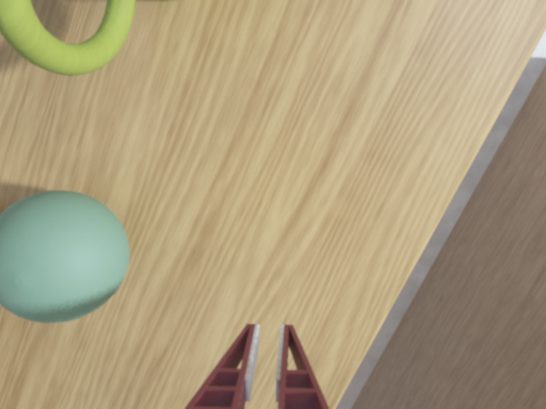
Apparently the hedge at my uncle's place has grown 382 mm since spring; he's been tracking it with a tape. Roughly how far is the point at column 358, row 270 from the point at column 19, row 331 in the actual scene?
181 mm
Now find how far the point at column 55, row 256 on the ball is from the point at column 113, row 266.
24 mm
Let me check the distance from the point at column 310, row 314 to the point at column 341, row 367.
35 mm
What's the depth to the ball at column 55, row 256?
167 mm
